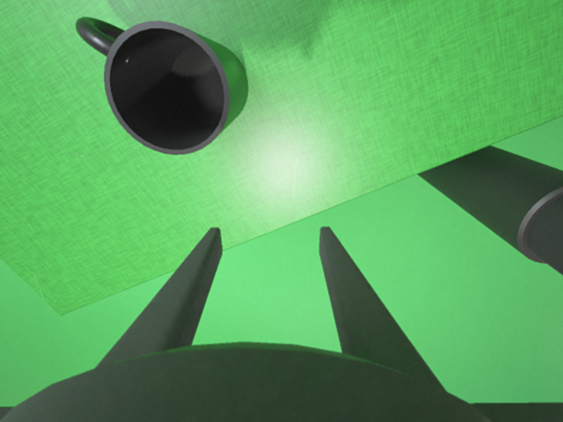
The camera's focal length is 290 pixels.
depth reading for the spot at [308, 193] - 28.7 centimetres
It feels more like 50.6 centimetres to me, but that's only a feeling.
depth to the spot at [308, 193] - 28.7 centimetres
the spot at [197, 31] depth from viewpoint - 22.8 centimetres
